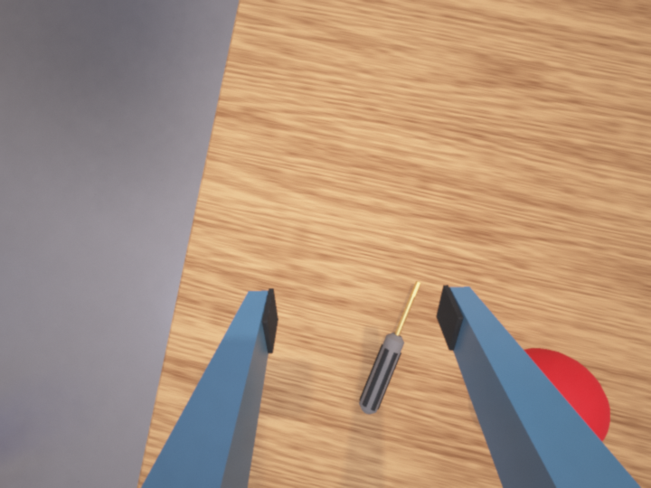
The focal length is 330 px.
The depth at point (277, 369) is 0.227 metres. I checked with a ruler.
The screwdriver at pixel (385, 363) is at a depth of 0.21 metres.
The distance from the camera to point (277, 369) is 0.227 metres.
